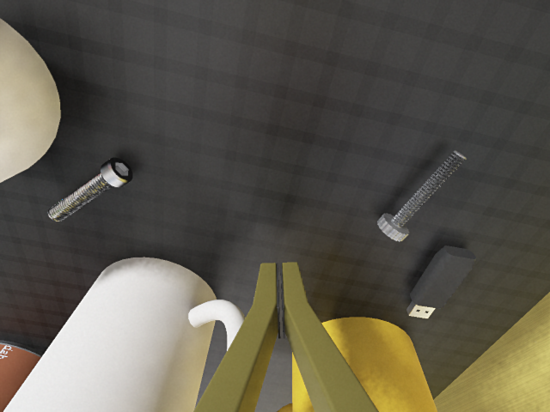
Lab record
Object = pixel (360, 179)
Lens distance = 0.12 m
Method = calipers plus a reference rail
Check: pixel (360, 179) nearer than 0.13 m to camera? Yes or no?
yes

